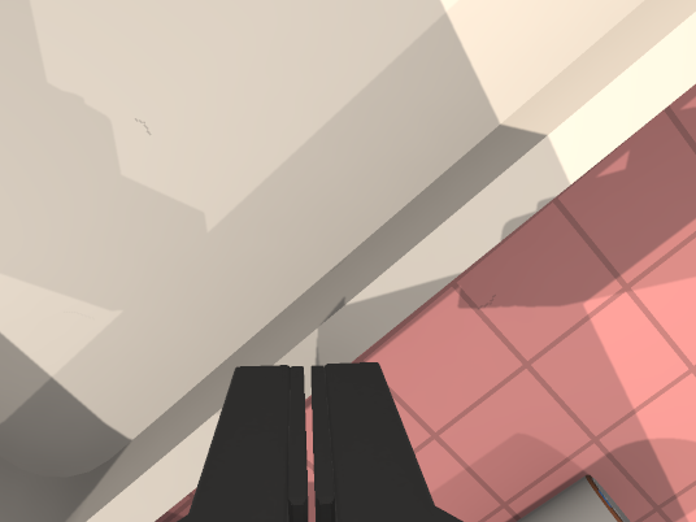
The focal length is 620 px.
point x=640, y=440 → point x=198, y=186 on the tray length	0.1m
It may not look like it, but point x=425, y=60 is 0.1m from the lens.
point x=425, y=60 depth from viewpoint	0.1m
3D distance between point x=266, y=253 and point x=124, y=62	0.04m
